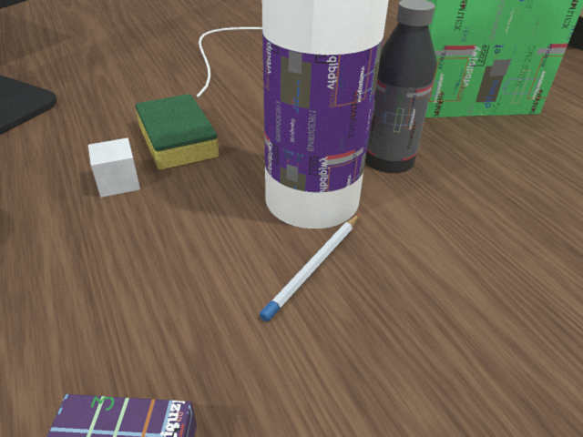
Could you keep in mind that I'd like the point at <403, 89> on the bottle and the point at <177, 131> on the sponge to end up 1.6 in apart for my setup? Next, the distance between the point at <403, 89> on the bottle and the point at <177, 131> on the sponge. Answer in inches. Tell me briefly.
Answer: Around 8.8 in, point to point.
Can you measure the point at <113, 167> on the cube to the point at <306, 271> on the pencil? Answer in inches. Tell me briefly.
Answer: 8 in or so.
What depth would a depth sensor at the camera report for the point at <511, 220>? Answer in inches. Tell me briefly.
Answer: Maybe 17 in.
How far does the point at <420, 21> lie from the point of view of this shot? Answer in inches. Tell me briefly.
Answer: 15.6 in, roughly.
